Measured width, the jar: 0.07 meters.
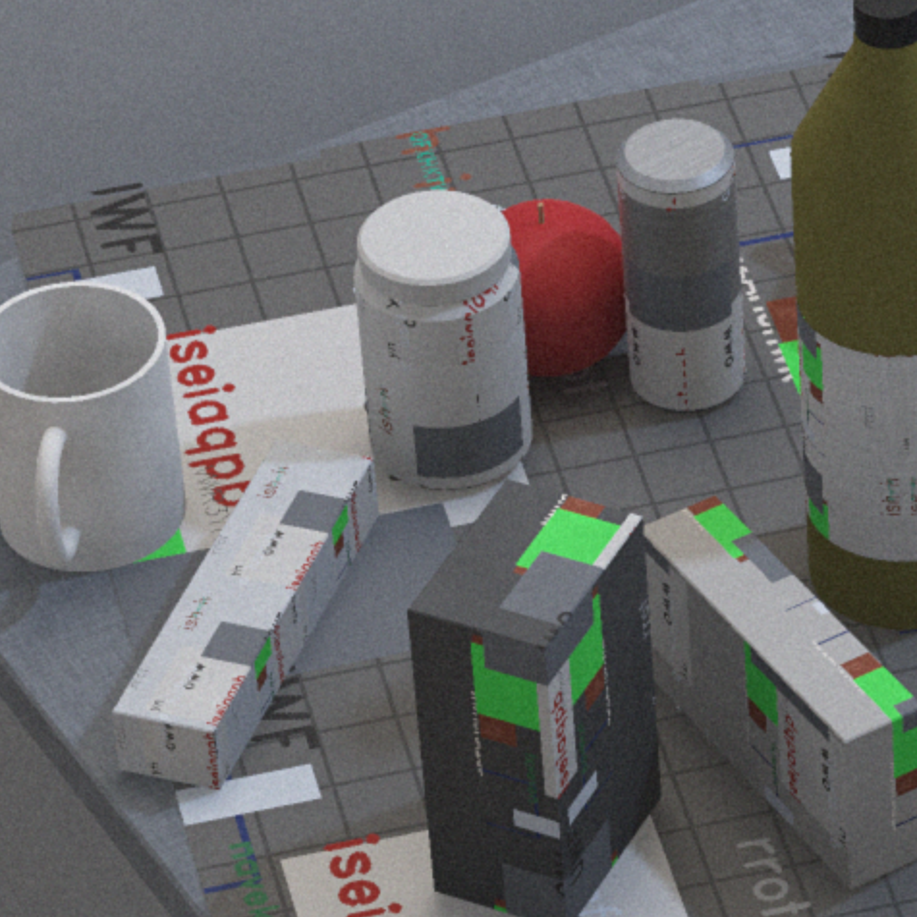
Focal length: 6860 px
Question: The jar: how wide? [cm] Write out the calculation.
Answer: Physical size ≈ 7.0 cm (your figure)
There's nothing to calculate: the width is 7.0 cm.
